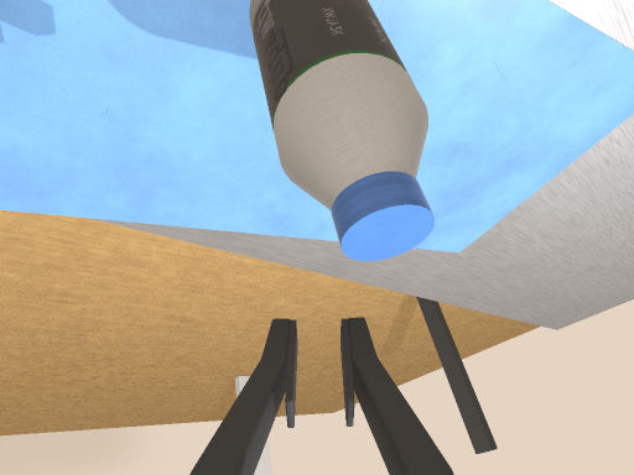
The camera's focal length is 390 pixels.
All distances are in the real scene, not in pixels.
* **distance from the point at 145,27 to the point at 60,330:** 235 cm
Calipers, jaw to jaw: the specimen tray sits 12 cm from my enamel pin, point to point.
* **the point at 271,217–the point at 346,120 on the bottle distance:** 21 cm
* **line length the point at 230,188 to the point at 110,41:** 12 cm
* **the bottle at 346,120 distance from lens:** 12 cm
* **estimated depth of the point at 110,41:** 18 cm
